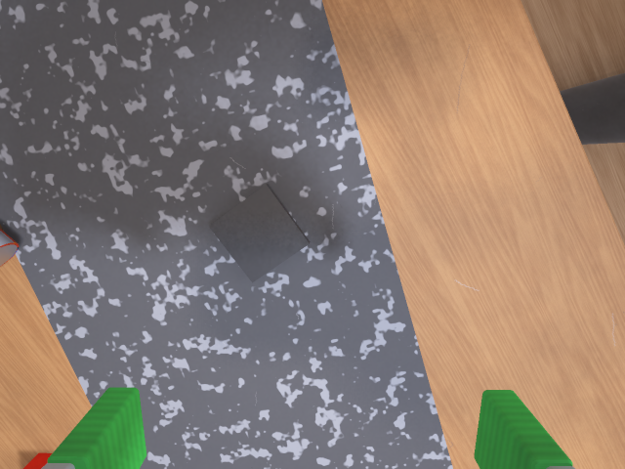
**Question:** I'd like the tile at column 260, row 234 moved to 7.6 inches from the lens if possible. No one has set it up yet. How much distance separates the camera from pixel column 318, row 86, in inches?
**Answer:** 8.8 inches

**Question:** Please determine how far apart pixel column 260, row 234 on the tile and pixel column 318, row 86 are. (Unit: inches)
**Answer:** 4 inches

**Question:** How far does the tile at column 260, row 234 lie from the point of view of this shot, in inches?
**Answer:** 9.4 inches

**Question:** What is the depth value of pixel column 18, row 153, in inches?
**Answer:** 9.4 inches

